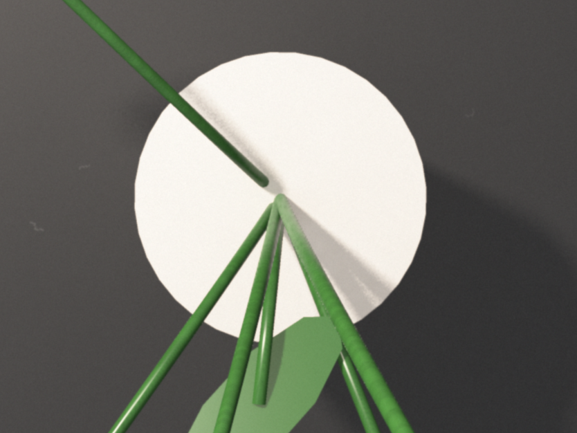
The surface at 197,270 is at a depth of 59.9 cm.
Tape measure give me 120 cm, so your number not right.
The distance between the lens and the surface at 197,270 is 120 cm.
